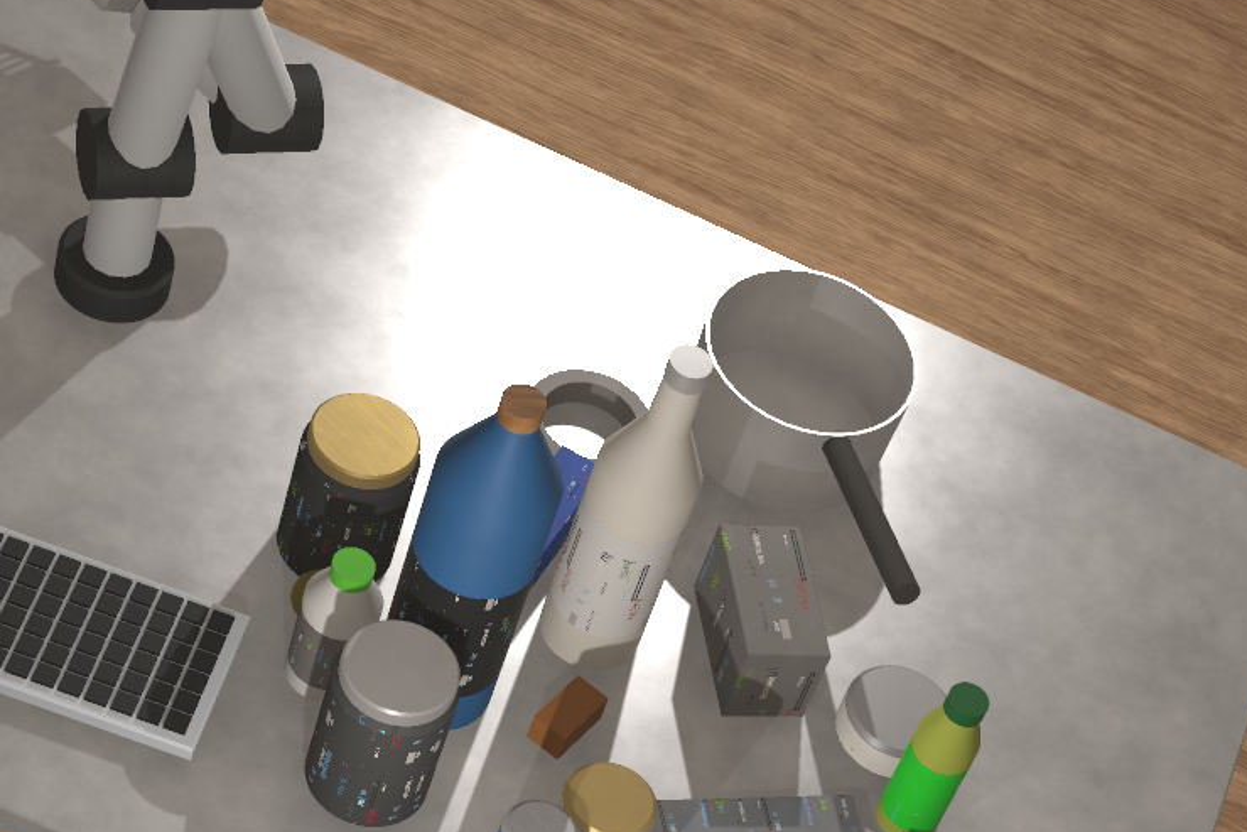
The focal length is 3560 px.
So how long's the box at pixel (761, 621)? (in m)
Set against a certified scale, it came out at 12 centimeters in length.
0.12 meters
